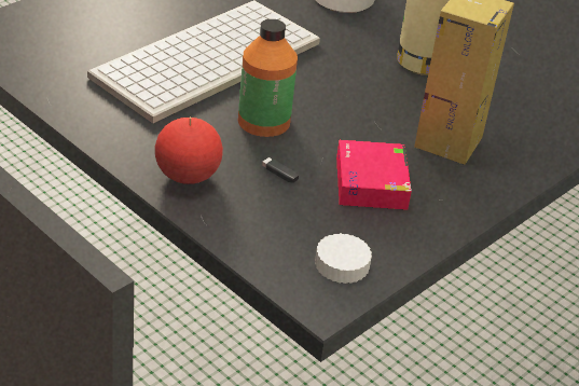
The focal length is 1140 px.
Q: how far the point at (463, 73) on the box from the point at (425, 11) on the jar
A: 0.18 m
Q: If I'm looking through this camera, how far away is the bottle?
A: 1.35 m
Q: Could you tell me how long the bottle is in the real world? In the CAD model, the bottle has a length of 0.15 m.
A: 0.15 m
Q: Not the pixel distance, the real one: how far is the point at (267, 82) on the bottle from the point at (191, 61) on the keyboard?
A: 0.18 m
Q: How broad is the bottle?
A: 0.06 m
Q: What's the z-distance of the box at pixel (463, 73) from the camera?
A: 1.33 m
